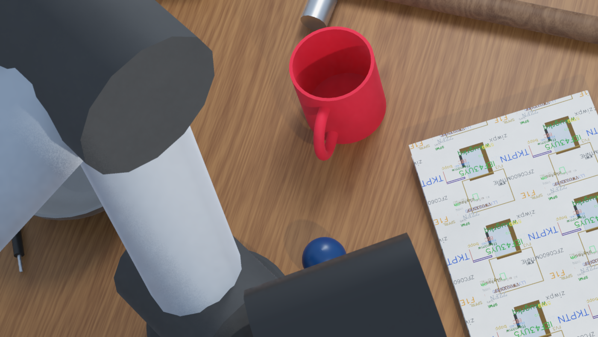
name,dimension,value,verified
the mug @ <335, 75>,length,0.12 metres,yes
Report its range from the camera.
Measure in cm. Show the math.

Actual span = 12.0 cm (your figure)
Opposite edges: (320, 29), (356, 141)
Span in the image = √((356 − 320)² + (141 − 29)²) = 118 px
Focal length ≈ 1420 px
Distance from the camera = focal length × actual span ÷ span in the image = 1420 × 12.0 ÷ 118 = 144.4 cm
